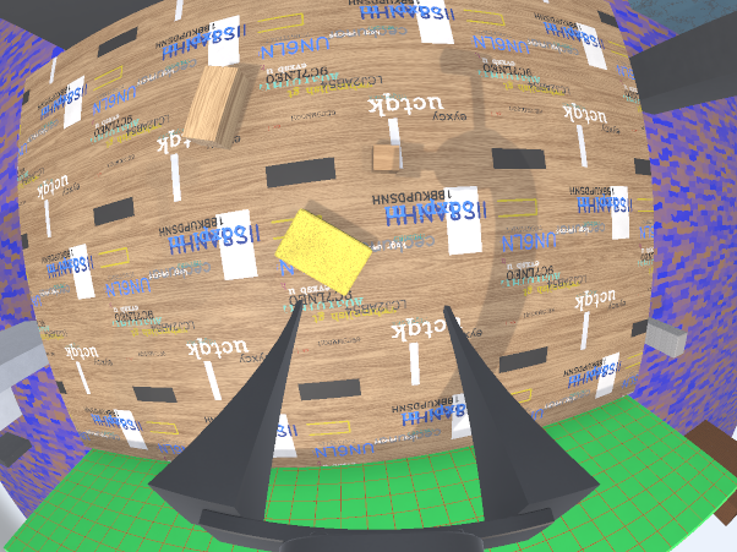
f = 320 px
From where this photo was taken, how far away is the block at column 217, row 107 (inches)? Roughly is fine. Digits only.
13
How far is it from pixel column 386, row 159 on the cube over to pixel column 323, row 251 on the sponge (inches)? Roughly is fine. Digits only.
5
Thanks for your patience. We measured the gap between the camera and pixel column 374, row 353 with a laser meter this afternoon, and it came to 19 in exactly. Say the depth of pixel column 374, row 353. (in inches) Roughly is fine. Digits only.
19
